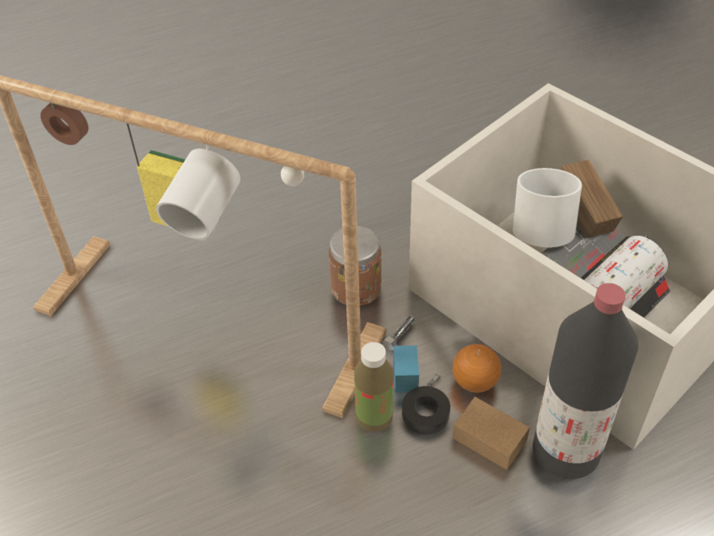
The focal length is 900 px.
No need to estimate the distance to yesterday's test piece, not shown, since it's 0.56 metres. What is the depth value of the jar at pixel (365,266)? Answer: Approx. 1.28 metres.
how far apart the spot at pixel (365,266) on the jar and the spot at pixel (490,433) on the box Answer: Approx. 0.297 metres.
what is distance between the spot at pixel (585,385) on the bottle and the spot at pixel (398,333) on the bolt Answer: Approx. 0.354 metres.
